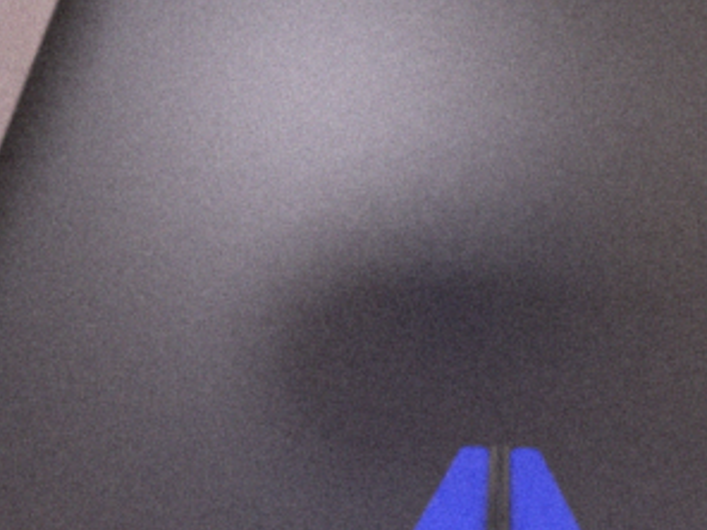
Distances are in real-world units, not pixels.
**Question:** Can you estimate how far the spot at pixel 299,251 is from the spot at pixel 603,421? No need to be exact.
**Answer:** 0.07 meters.

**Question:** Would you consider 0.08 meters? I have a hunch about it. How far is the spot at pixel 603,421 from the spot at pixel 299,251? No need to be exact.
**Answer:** 0.07 meters.

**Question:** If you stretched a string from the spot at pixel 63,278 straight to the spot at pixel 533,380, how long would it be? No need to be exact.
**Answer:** 0.09 meters.

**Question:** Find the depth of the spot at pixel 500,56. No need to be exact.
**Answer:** 0.16 meters.

